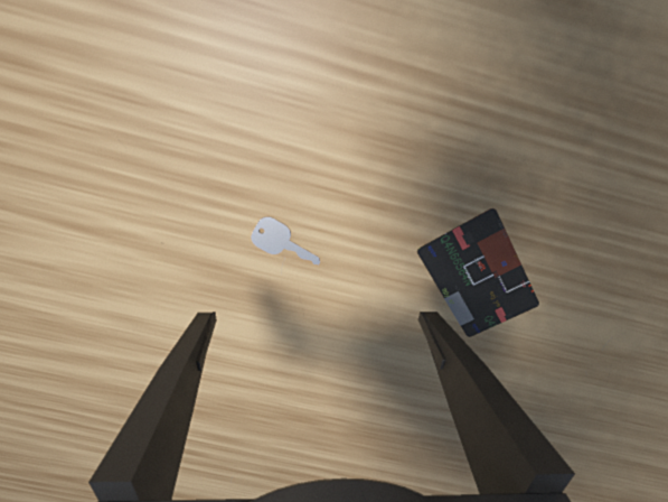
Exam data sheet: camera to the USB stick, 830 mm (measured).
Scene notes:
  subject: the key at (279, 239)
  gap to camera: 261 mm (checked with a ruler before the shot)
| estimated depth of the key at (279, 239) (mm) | 261 |
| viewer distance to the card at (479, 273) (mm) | 280 |
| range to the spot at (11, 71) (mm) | 214 |
